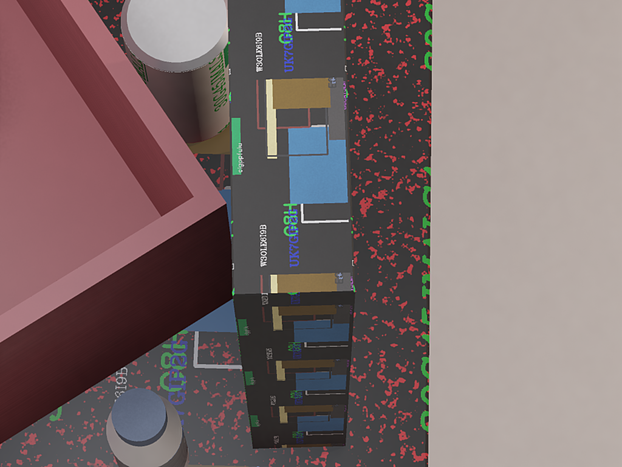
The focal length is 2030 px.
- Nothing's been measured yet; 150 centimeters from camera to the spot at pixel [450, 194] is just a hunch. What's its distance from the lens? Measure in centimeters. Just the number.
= 206.6
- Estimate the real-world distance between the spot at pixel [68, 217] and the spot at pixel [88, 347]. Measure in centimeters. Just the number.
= 12.9
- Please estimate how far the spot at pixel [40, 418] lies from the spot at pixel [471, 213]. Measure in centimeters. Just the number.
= 90.9
